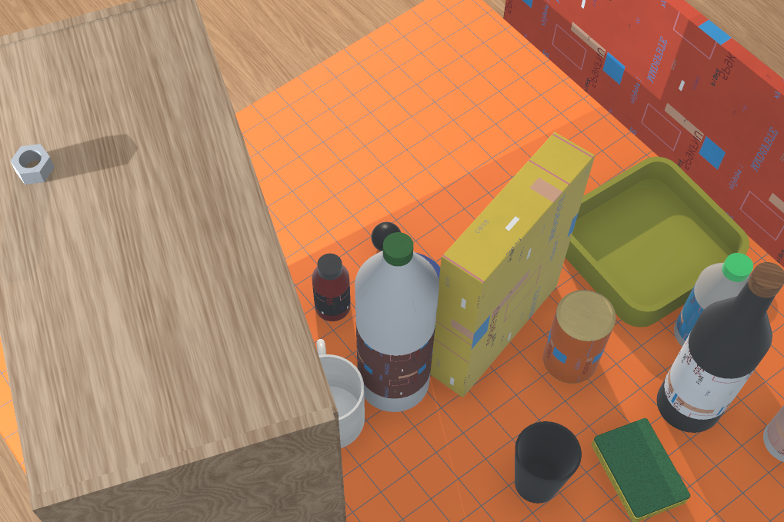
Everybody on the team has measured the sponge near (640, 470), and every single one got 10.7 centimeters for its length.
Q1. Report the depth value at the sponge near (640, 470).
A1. 124.2 centimeters

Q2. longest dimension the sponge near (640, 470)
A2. 10.7 centimeters

